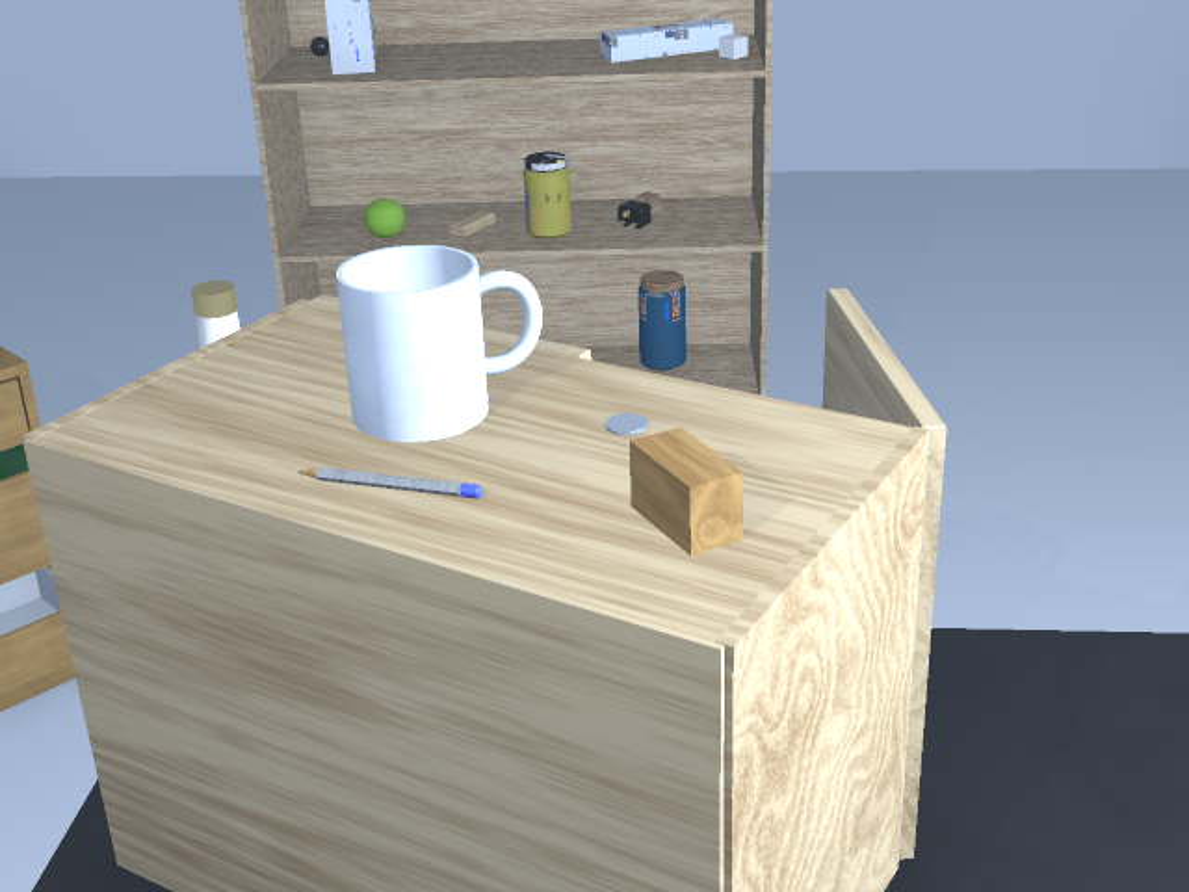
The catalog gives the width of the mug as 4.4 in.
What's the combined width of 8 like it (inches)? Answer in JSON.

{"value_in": 35.2}

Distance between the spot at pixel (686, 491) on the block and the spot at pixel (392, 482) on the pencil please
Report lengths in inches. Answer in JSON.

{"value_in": 6.5}

